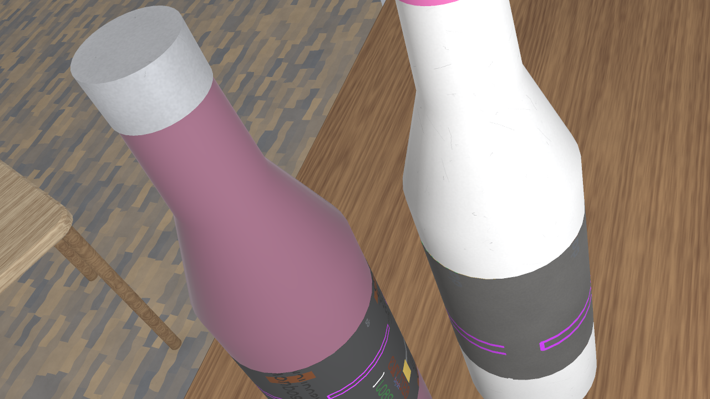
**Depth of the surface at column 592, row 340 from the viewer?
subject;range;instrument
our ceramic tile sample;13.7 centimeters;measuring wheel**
around 29.3 centimeters

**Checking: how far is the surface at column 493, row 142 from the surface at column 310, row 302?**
around 7.4 centimeters

